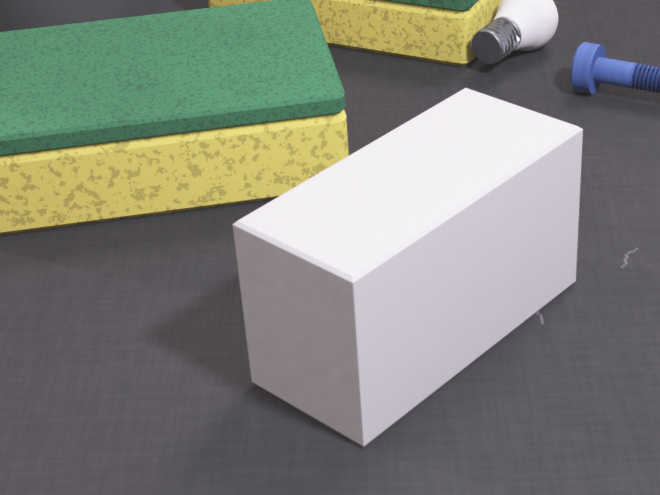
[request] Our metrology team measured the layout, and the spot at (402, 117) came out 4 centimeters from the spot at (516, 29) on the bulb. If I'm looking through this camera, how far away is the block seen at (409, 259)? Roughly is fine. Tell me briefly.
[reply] 22 centimeters.
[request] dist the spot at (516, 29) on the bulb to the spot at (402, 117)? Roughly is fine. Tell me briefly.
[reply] It's 4 centimeters, as stated.
